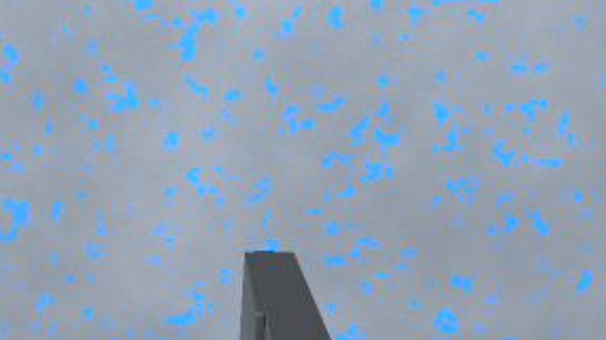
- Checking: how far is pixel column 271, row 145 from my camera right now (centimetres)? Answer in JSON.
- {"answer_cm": 24.5}
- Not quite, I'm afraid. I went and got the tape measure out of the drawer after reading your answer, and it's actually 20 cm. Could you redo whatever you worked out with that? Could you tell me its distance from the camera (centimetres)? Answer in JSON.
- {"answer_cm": 20}
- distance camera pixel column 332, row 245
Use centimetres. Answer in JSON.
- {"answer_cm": 21.4}
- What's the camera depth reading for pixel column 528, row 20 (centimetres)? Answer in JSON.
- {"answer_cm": 20.1}
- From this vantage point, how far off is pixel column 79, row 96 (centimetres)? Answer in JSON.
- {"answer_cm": 18.6}
